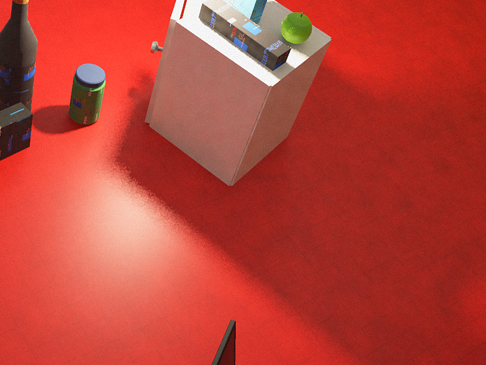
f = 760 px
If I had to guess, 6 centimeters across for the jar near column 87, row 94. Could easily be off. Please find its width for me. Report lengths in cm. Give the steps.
Depth ≈ 157.7 cm
Endpoints: (71, 91), (102, 96)
Size in the image = √((102 − 71)² + (96 − 91)²) = 31 px
Actual size = depth × size in the image / focal length = 157.7 × 31 / 760 = 6.4 cm
